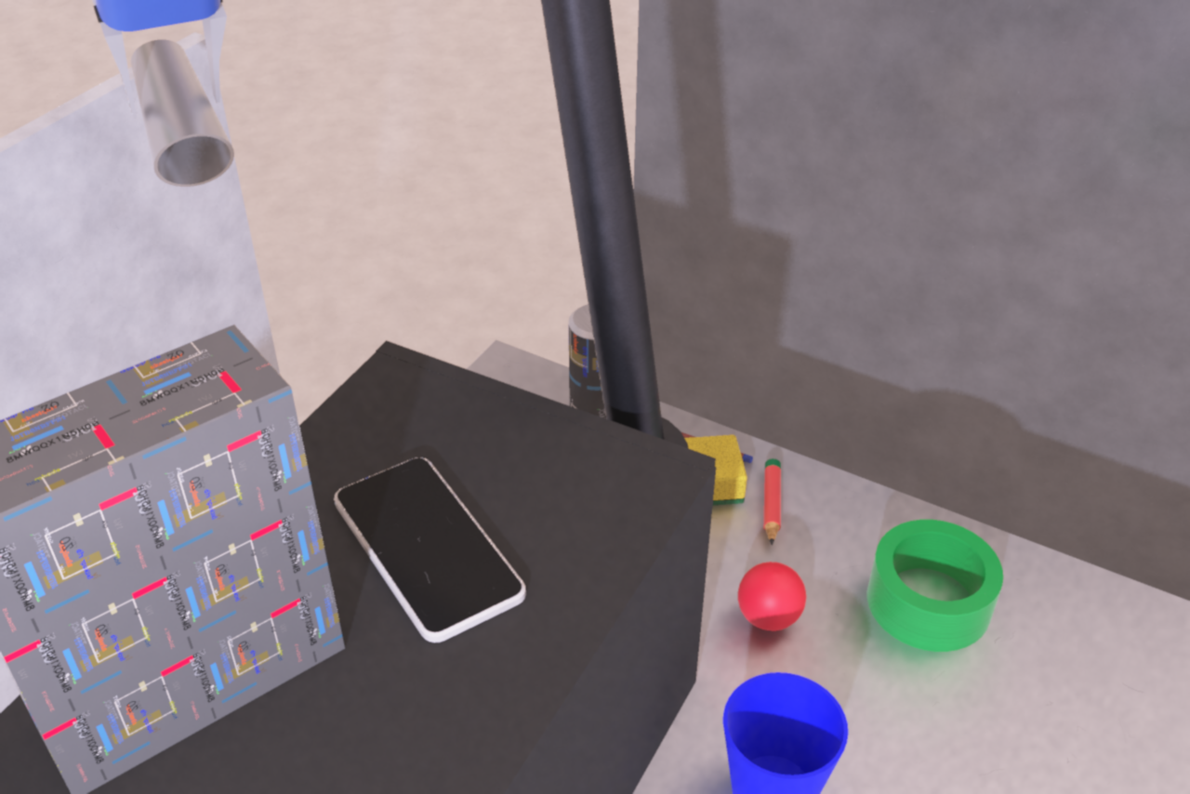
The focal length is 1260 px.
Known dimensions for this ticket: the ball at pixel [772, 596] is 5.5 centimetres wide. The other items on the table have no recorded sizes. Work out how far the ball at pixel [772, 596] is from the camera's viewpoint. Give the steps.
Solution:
True size = 5.5 cm (your figure)
Edge pixels: (741, 580), (802, 611)
Apparent size = √((802 − 741)² + (611 − 580)²) = 68 px
Distance = focal length × true size ÷ apparent size = 1260 × 5.5 ÷ 68 = 101.9 cm
